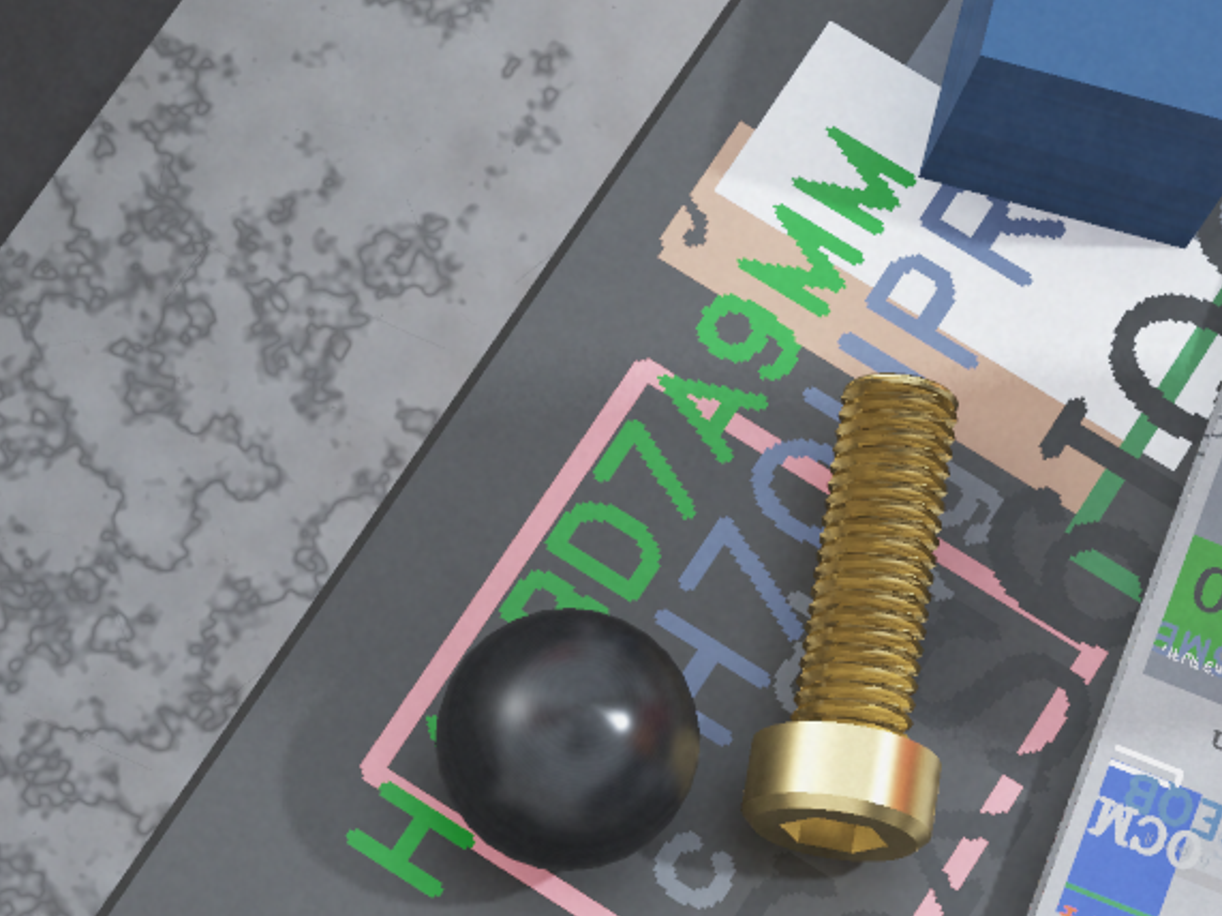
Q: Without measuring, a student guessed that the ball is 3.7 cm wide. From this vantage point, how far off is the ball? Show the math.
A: Real size ≈ 4.2 cm
Edges: (435, 739), (698, 739)
Apparent size = 698 - 435 = 263 px
Focal length ≈ 4070 px
Distance from the camera = focal length · real size / apparent size = 4070 · 4.2 / 263 = 65.0 cm
